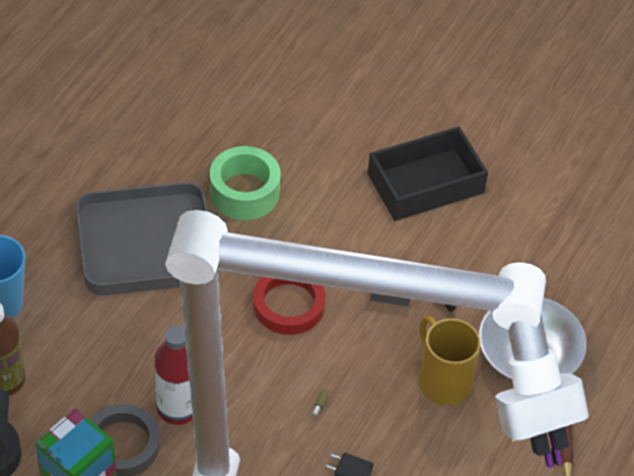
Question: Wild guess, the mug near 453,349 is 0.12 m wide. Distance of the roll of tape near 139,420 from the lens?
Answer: 2.48 m, roughly.

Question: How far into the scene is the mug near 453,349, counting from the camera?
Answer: About 2.54 m.

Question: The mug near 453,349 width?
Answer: The mug near 453,349: about 0.08 m.

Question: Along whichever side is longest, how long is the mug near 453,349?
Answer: Maybe 0.12 m.

